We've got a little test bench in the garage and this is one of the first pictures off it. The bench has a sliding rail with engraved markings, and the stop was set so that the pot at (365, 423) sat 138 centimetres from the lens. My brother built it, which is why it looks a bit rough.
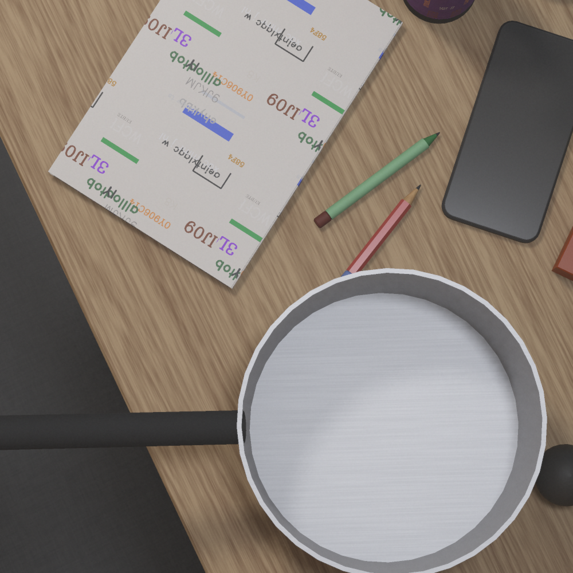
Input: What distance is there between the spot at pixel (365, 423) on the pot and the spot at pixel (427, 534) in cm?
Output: 9
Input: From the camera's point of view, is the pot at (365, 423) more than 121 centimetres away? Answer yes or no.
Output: Yes.
